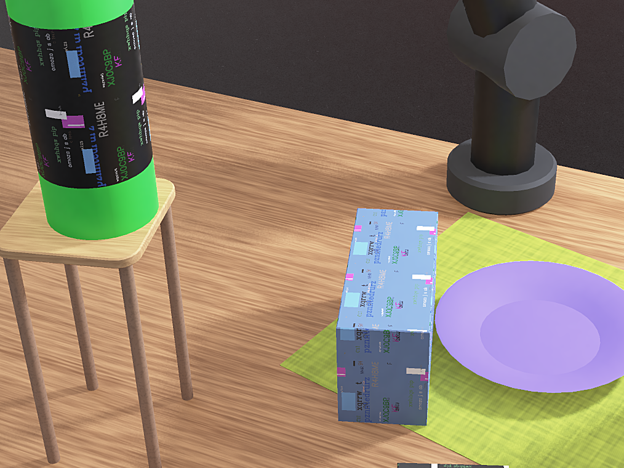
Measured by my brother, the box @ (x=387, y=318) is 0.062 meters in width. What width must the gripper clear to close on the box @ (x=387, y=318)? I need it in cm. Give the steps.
Real size ≈ 6.2 cm (your figure)
There's nothing to calculate: the width is 6.2 cm.
